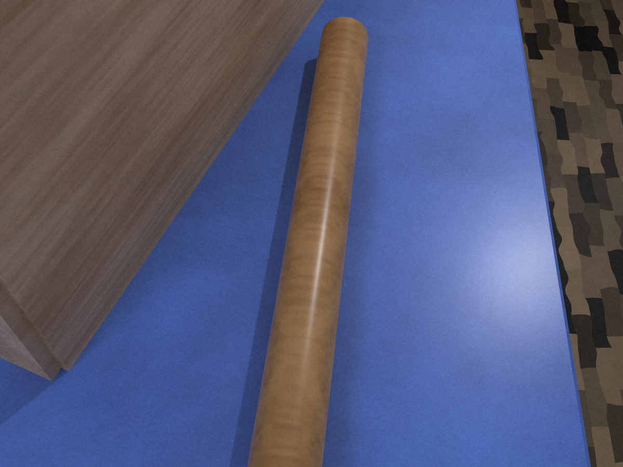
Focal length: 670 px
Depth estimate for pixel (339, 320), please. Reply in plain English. It's 27.1 cm away.
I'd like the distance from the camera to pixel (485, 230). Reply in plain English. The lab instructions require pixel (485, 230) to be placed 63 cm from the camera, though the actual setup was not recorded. 29.8 cm or so.
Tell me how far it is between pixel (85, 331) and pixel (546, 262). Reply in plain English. About 19.3 cm.
